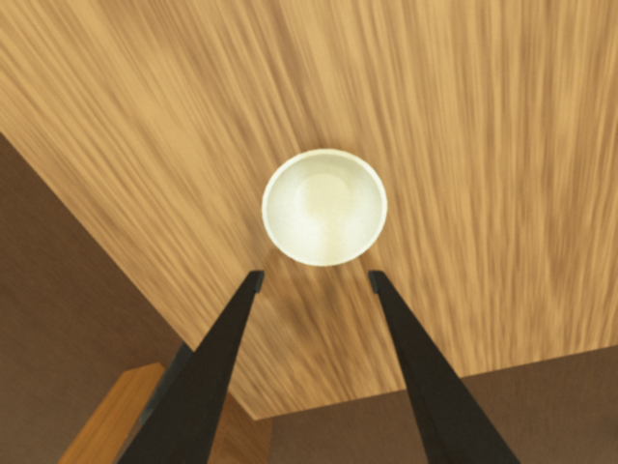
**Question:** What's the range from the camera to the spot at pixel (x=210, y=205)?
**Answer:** Roughly 21.3 cm.

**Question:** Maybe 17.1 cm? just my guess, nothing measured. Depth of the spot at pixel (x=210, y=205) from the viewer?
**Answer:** Roughly 21.3 cm.

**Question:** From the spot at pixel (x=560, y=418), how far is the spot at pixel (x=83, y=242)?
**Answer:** Roughly 271 cm.

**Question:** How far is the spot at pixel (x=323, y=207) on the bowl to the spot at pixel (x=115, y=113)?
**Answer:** Roughly 17.6 cm.

